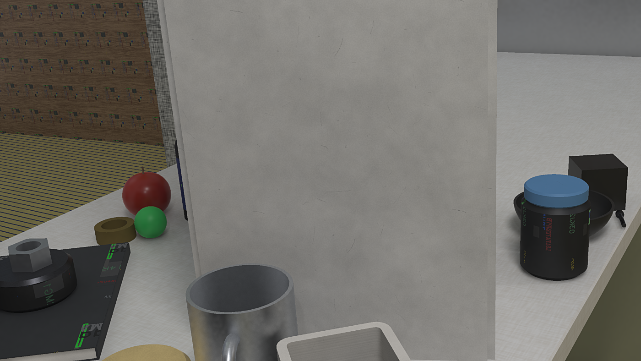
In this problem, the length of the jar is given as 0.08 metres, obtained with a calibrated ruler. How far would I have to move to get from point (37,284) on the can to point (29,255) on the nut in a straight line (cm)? 2.3
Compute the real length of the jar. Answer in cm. 8
